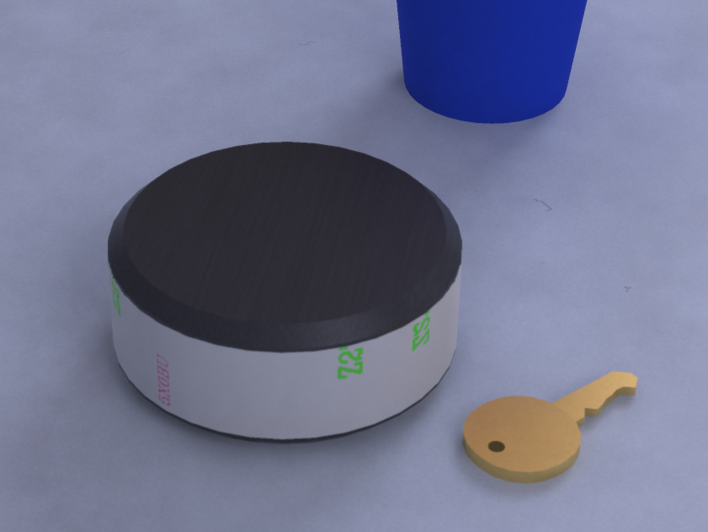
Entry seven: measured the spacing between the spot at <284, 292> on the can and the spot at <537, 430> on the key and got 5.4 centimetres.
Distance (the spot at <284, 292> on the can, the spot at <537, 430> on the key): 5.4 centimetres
